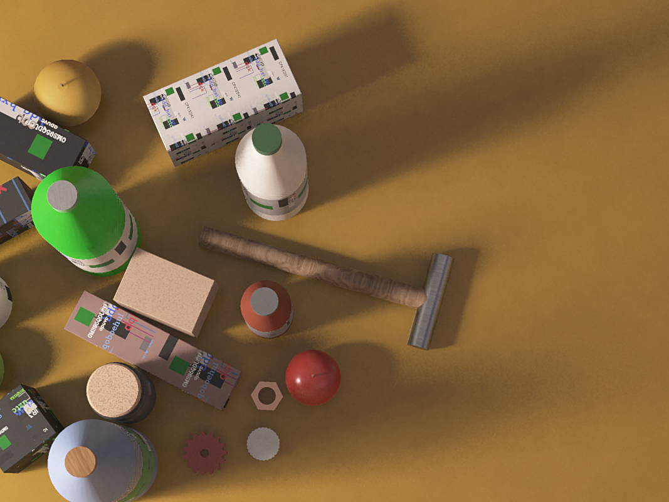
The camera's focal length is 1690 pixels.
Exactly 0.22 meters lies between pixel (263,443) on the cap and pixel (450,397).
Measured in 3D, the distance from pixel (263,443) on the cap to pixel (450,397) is 0.22 meters.
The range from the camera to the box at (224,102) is 1.88 meters.
